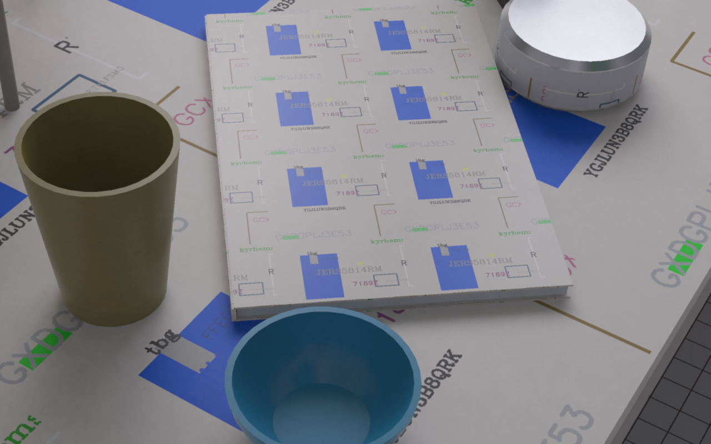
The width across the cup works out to 0.062 meters.
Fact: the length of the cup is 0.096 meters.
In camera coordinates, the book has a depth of 0.624 meters.
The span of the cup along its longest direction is 0.096 meters.
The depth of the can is 0.657 meters.
